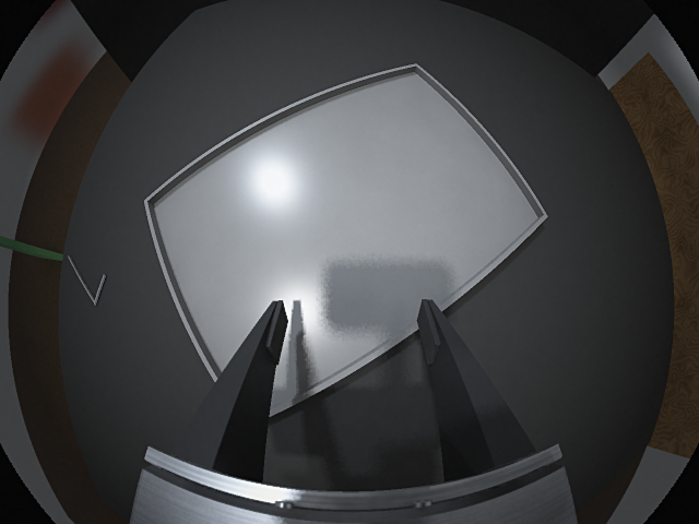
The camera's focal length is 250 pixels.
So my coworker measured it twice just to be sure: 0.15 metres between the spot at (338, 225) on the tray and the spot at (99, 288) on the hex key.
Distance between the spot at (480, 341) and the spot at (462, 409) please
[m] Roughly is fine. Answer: 0.06 metres.
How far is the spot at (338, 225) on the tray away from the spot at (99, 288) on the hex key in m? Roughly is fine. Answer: 0.15 metres.
